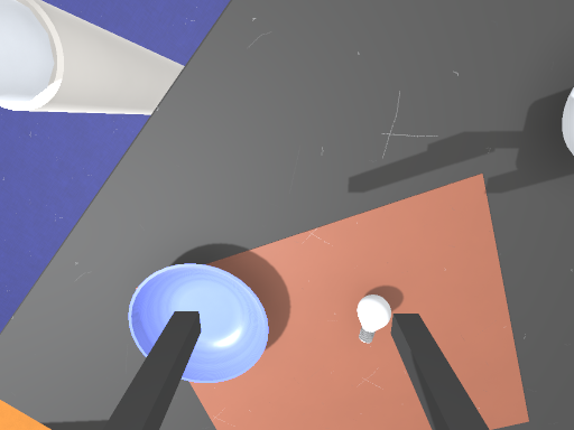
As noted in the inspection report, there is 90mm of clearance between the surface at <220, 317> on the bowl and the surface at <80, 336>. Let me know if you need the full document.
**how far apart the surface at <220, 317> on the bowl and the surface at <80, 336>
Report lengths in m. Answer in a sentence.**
The 3D distance between the surface at <220, 317> on the bowl and the surface at <80, 336> comes to 0.09 m.

